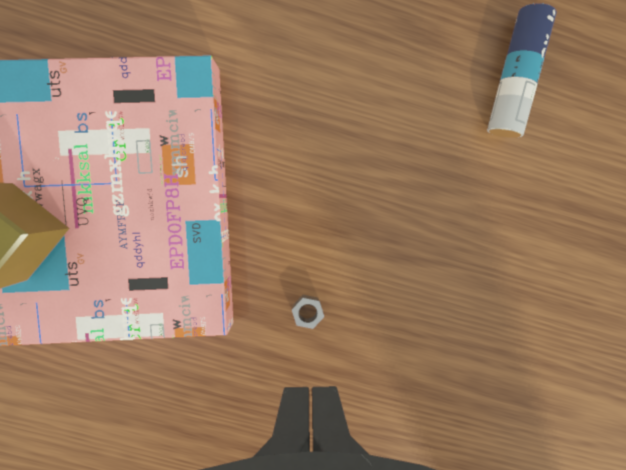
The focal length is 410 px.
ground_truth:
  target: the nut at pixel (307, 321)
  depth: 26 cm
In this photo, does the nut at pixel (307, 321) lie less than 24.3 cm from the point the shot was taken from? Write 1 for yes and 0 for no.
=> 0
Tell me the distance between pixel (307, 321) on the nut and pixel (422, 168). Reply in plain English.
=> Taking depth into account, pixel (307, 321) on the nut and pixel (422, 168) are 12.3 cm apart.
